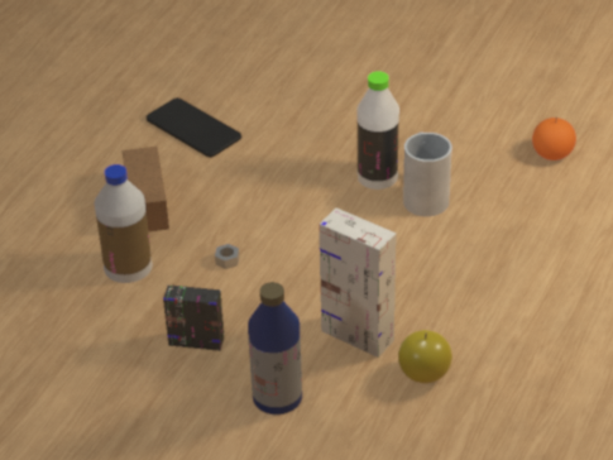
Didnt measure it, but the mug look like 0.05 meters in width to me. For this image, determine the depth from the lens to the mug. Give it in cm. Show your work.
Actual size ≈ 6.5 cm
Edge pixels: (405, 173), (450, 175)
Size in pixels = √((450 − 405)² + (175 − 173)²) = 45 px
Focal length ≈ 1610 px
Distance = focal length × actual size / size in pixels = 1610 × 6.5 / 45 = 232.6 cm
